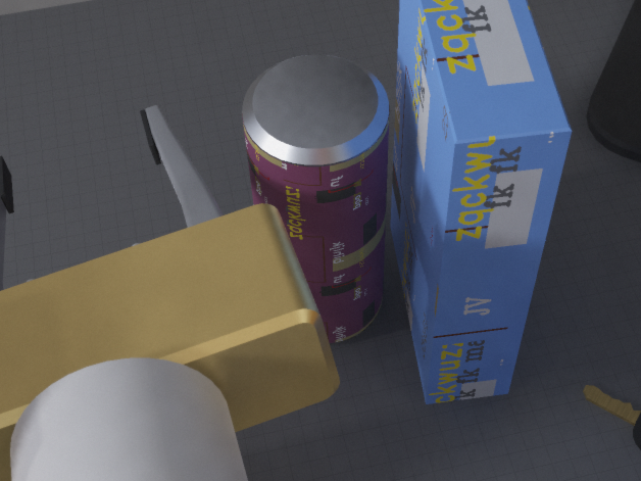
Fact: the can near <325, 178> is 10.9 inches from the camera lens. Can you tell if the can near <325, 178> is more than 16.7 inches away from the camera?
No.
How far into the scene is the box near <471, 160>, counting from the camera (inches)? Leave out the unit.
9.4
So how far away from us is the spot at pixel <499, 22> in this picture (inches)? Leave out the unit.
10
